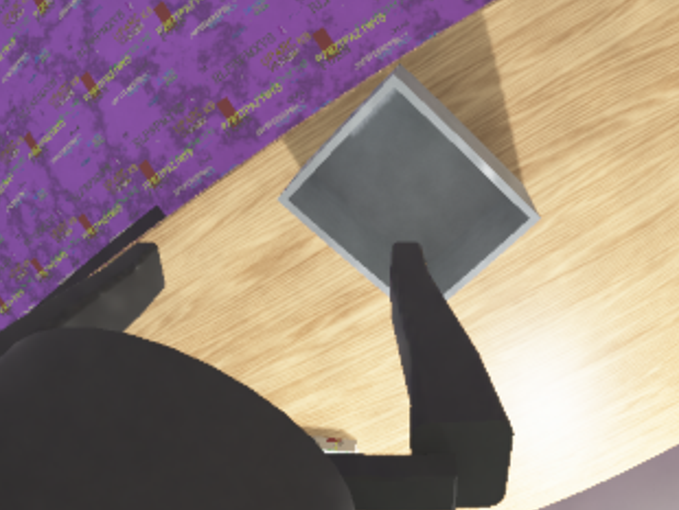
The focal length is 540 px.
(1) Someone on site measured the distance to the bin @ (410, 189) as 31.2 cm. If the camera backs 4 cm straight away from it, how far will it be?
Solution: 35.2 cm
